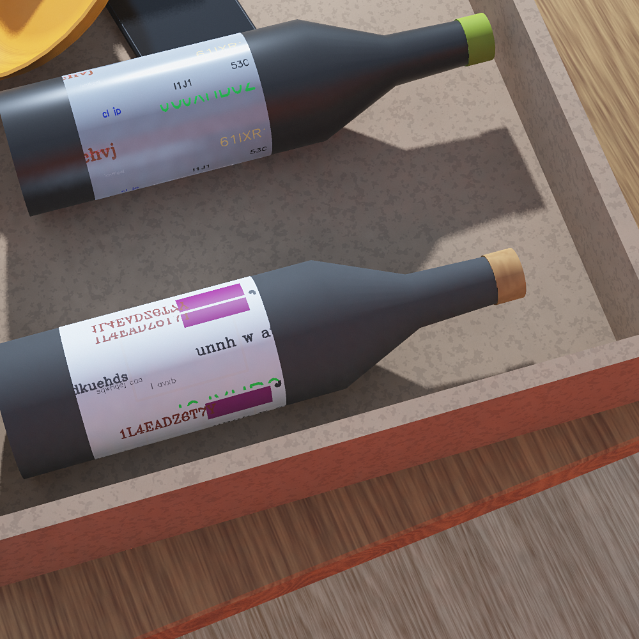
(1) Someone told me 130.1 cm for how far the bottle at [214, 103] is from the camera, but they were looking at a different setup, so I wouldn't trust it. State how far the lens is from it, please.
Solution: 86.6 cm
